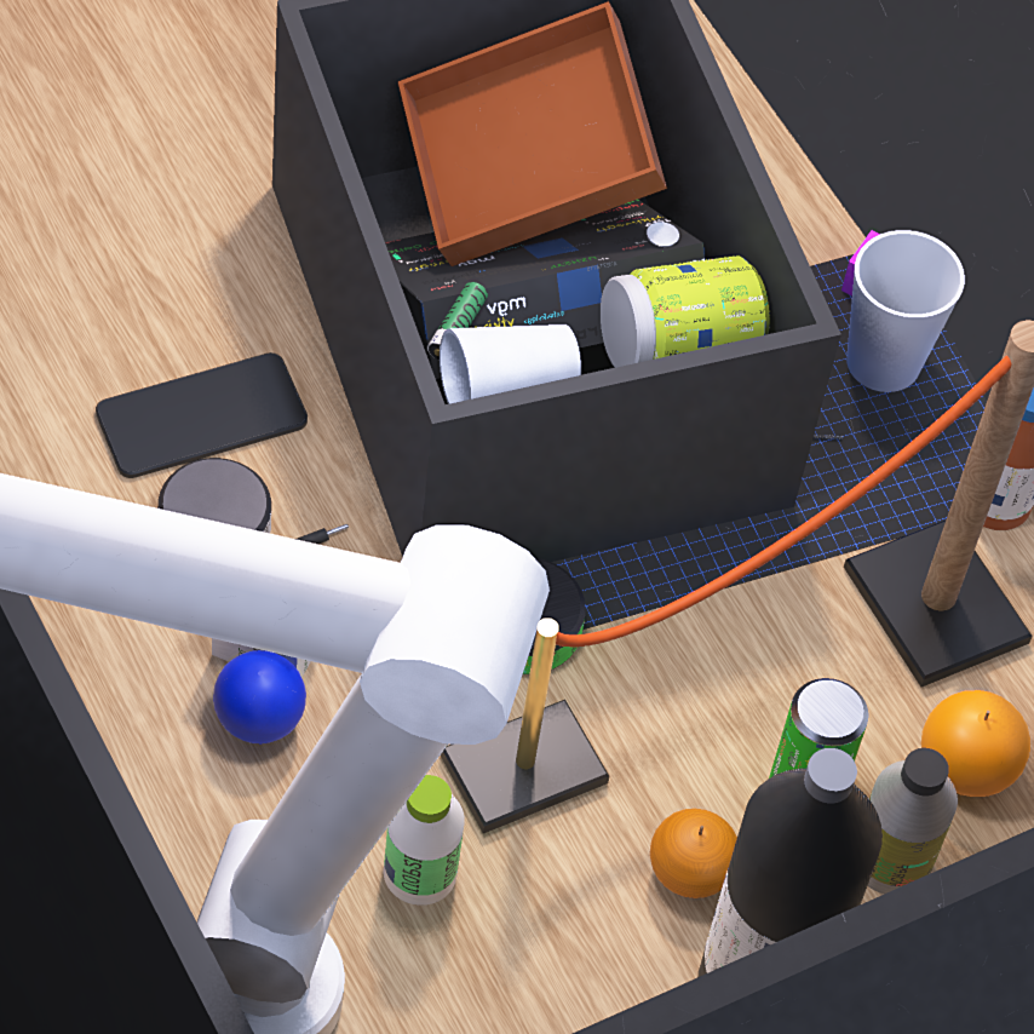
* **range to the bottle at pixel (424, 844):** 225 cm
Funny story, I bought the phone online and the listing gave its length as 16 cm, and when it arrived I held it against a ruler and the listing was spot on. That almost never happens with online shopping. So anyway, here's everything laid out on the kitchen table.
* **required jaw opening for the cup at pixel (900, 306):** 8 cm
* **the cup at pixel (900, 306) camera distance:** 271 cm
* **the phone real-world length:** 16 cm
